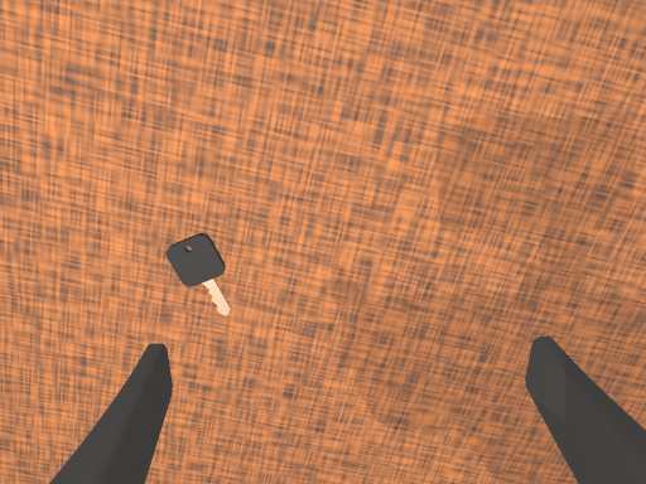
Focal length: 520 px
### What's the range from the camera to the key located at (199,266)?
29.8 centimeters

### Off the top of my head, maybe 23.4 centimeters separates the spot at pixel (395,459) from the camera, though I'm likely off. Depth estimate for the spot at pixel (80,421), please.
34.5 centimeters

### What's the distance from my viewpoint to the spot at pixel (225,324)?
31.6 centimeters

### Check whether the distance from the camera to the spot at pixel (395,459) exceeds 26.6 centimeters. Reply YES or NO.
YES

